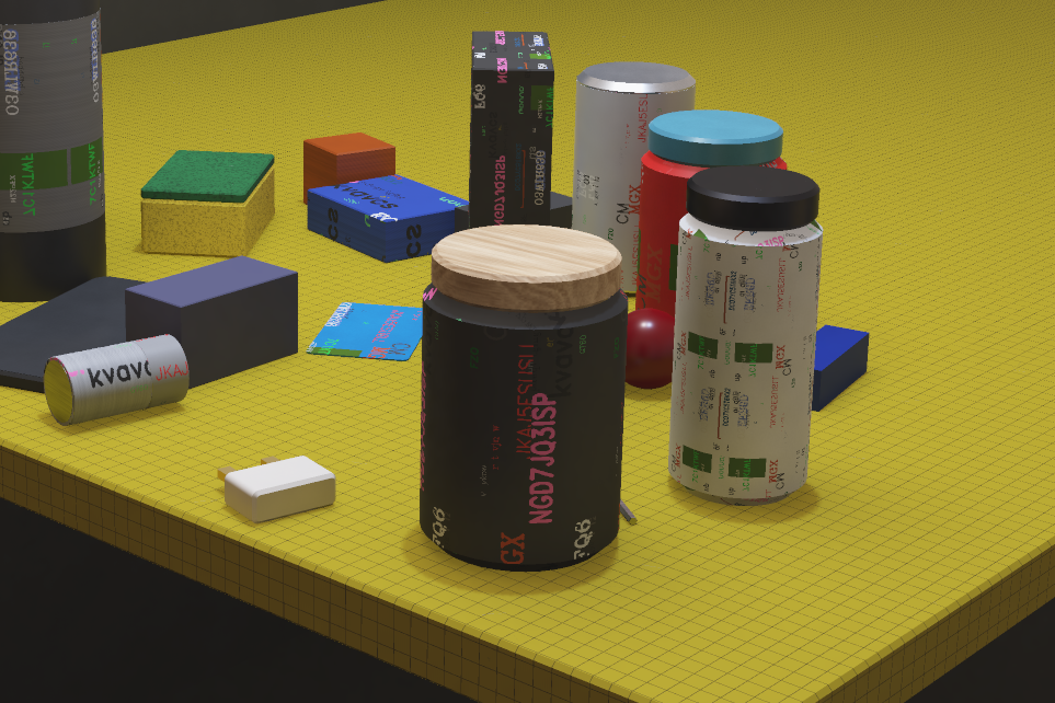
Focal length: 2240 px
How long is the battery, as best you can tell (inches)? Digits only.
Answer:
2.7
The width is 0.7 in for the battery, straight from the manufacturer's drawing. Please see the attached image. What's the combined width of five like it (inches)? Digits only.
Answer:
3.5
